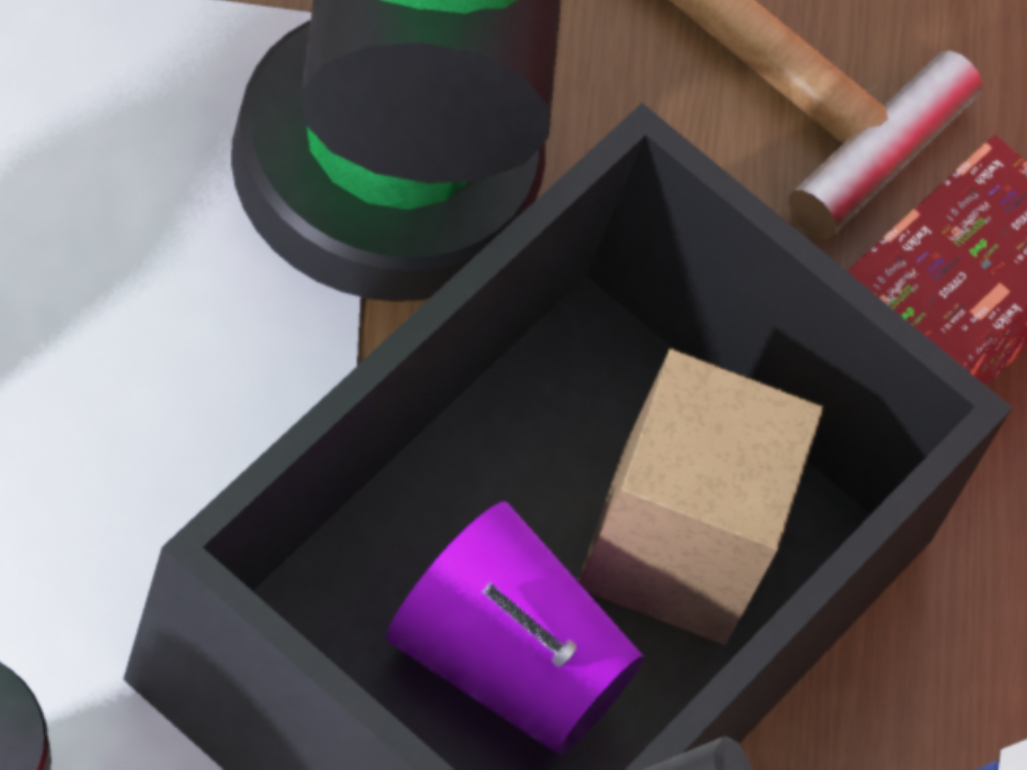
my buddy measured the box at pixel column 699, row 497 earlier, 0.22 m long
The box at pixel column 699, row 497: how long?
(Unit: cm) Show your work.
True span ≈ 22.0 cm (as stated)
There's nothing to calculate: the length is 22.0 cm.
